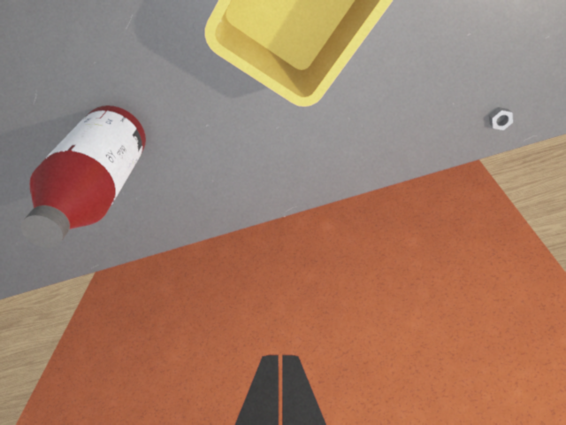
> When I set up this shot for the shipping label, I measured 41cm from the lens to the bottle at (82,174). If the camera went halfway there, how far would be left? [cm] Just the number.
20.5
